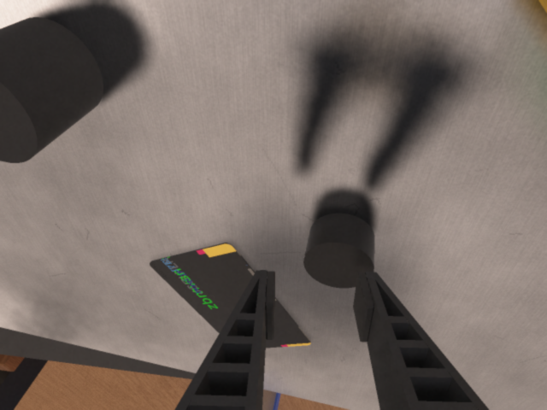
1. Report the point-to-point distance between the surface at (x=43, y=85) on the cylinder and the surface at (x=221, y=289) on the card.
122 millimetres
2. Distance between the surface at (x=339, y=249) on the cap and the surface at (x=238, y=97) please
62 millimetres
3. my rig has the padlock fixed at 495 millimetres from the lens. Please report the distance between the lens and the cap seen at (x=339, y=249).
129 millimetres
